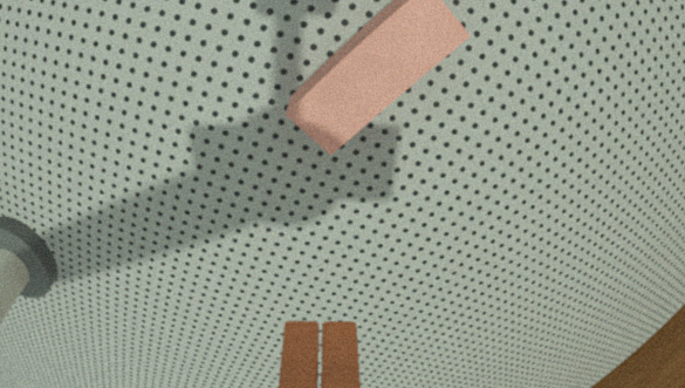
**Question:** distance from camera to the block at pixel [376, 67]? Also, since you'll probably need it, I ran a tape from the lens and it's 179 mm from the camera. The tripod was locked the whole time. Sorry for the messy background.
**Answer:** The range from the camera to the block at pixel [376, 67] is 179 mm.

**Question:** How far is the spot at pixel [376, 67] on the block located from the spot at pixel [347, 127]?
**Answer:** Taking depth into account, the spot at pixel [376, 67] on the block and the spot at pixel [347, 127] are 35 mm apart.

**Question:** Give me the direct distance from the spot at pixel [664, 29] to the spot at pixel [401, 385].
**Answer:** A straight line from the spot at pixel [664, 29] to the spot at pixel [401, 385] would be 418 mm long.

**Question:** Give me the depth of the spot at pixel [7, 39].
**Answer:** The camera sees the spot at pixel [7, 39] at a depth of 177 mm.

